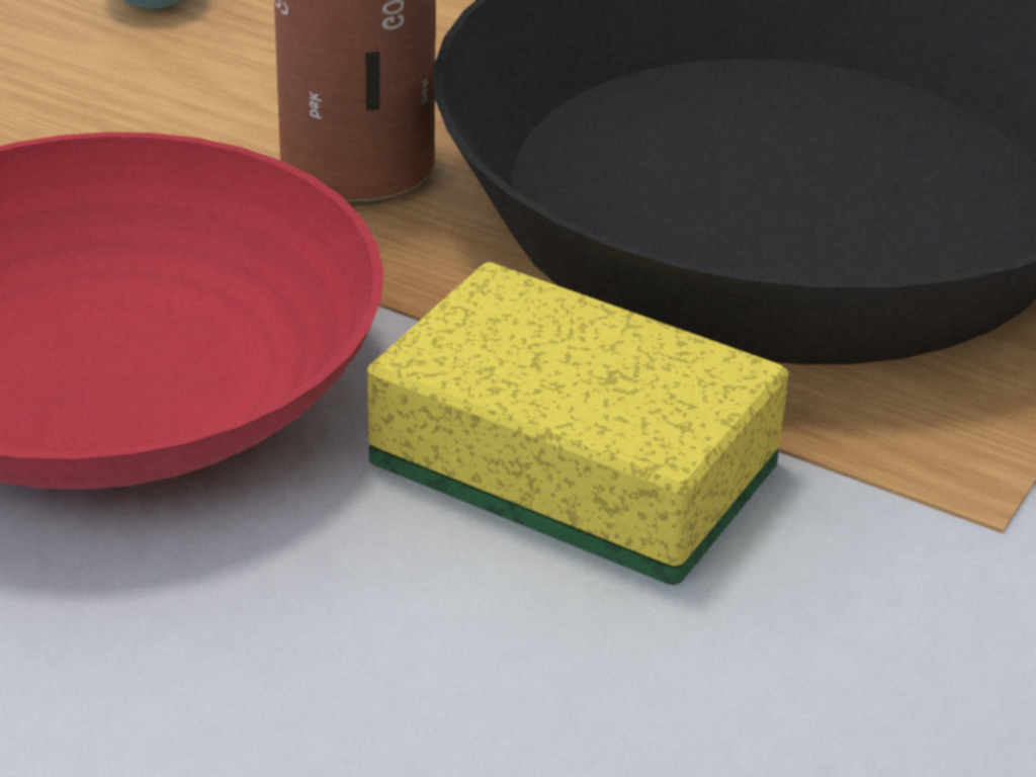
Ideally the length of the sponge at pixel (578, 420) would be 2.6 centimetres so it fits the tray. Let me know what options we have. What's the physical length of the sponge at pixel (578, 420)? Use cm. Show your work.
Depth ≈ 63.9 cm
Endpoints: (395, 343), (758, 488)
Size in pixels = √((758 − 395)² + (488 − 343)²) = 391 px
Focal length ≈ 2250 px
Physical size = depth × size in pixels / focal length = 63.9 × 391 / 2250 = 11.1 cm
